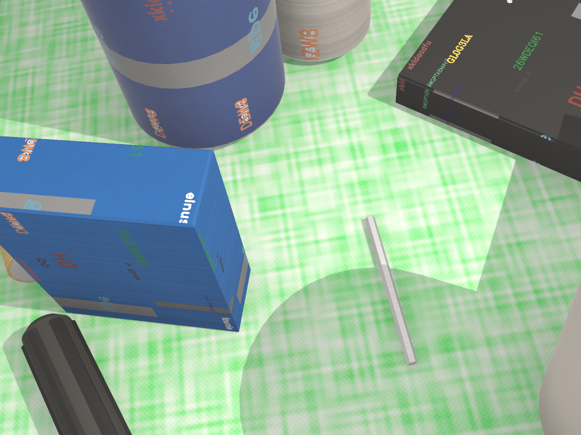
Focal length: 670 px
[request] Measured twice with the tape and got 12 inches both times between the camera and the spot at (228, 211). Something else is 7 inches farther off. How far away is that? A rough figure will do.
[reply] 19 inches.
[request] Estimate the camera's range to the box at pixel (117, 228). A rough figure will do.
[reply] 10 inches.
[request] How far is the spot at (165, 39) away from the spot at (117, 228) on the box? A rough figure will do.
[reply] 4 inches.
